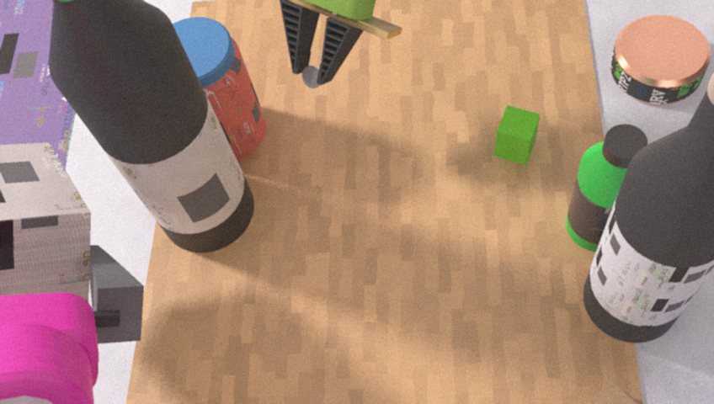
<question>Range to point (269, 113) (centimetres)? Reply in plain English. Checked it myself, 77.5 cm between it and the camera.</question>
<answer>77.5 cm from the camera.</answer>
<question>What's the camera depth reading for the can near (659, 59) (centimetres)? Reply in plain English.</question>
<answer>71.5 cm.</answer>
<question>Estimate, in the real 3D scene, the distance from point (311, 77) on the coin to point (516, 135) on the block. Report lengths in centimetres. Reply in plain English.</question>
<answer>Straight line: 18.5 cm.</answer>
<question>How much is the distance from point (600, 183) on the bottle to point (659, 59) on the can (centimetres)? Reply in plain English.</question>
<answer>I get 19.9 cm.</answer>
